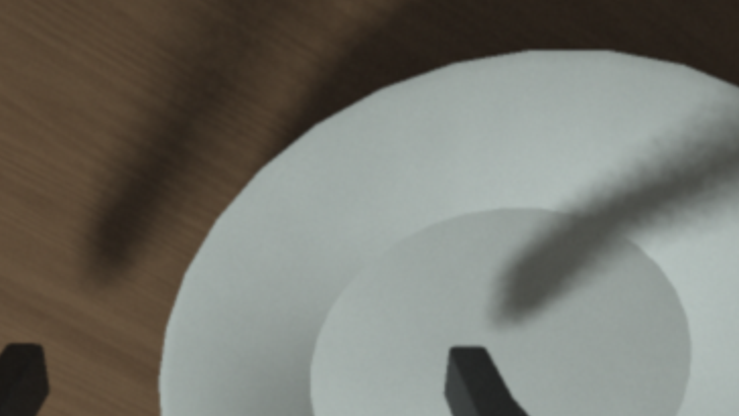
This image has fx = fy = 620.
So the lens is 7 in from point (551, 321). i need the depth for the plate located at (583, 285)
The depth is 6.9 in.
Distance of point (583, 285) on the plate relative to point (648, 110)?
It comes to 2 in.
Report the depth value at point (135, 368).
6.8 in.
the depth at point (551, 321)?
7 in from the camera.
